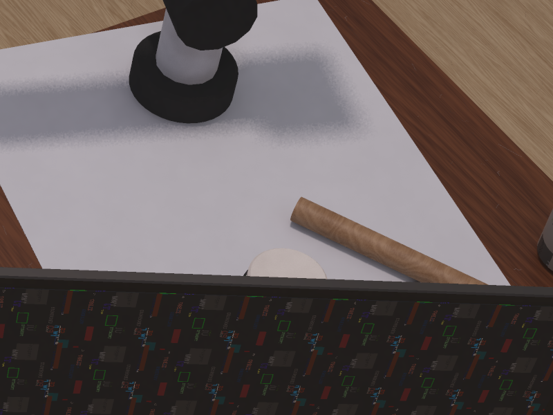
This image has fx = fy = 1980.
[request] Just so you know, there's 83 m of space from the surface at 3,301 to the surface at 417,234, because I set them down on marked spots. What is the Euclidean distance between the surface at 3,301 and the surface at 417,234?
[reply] That 83 m doesn't fit this picture. I'd estimate 83 cm.
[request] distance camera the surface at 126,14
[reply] 316 cm
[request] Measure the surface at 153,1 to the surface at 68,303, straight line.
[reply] 212 cm
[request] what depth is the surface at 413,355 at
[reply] 119 cm
